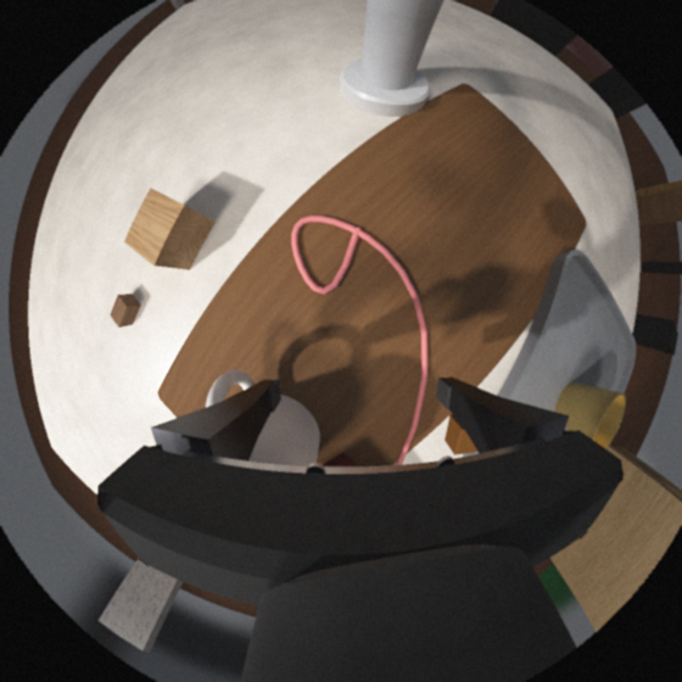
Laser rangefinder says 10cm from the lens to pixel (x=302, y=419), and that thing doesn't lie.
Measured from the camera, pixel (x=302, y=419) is 10cm away.
